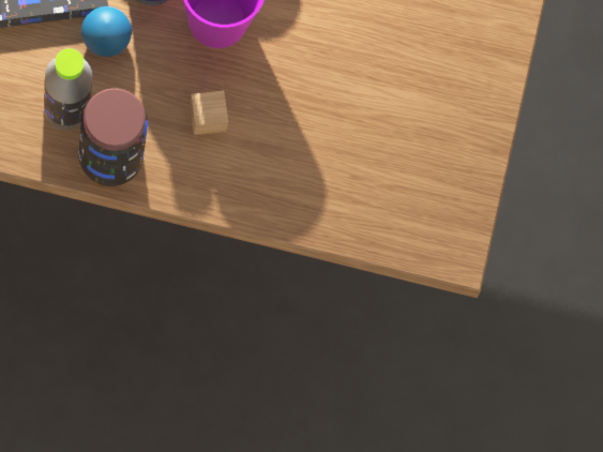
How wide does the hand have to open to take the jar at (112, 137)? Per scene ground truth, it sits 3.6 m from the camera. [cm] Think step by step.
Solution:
Distance from the camera ≈ 360.0 cm (as stated)
Opposite edges: (81, 135), (145, 139)
Apparent span = √((145 − 81)² + (139 − 135)²) = 64 px
Focal length ≈ 3510 px
Physical span = distance from the camera × apparent span ÷ focal length = 360.0 × 64 ÷ 3510 = 6.6 cm
